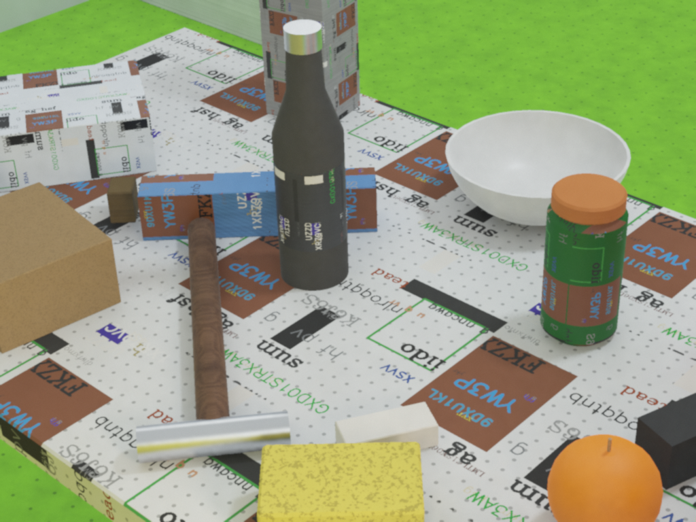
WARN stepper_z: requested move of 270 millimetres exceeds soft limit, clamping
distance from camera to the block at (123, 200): 1225 millimetres
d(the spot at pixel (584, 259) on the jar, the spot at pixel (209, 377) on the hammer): 300 millimetres
